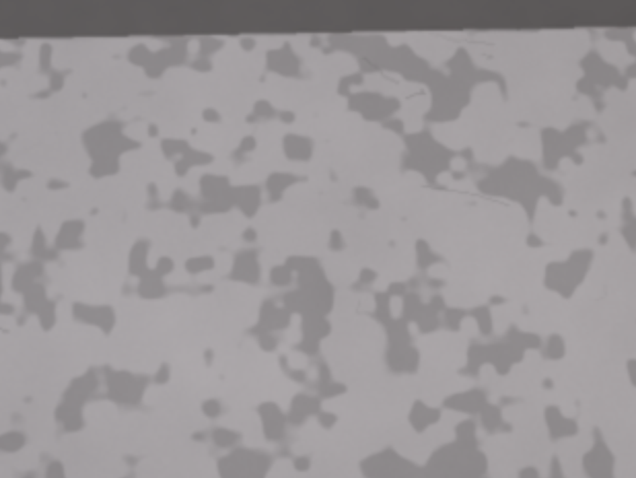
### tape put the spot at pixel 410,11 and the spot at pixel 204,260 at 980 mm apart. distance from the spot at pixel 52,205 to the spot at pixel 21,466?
~54 mm.

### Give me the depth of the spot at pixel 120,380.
~199 mm.

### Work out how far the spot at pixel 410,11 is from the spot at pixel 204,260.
980 mm.

